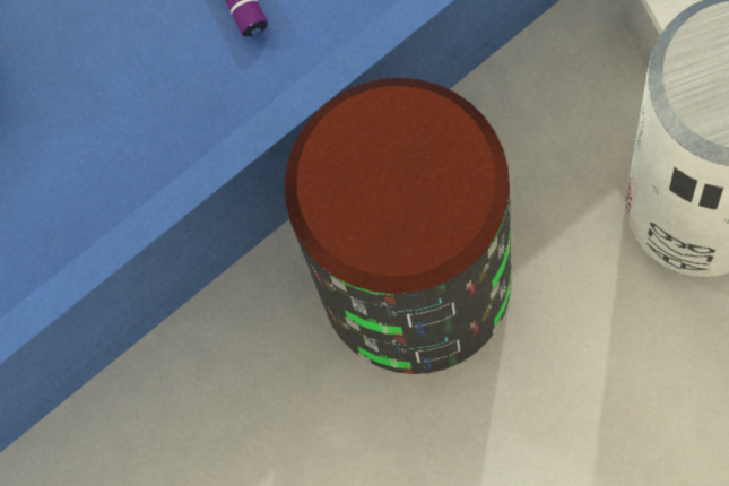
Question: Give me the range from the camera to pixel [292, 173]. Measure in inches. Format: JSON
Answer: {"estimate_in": 23.4}

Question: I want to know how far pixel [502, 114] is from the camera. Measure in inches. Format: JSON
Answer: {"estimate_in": 28.4}

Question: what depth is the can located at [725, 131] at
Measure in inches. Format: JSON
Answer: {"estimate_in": 22.6}

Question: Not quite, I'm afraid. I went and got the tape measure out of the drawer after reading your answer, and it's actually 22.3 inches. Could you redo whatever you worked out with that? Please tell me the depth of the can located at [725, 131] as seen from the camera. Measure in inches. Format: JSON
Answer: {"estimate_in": 22.3}

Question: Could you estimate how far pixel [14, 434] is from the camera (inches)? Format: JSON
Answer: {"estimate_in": 27.1}

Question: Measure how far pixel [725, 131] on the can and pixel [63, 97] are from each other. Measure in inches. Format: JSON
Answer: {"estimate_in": 10.2}

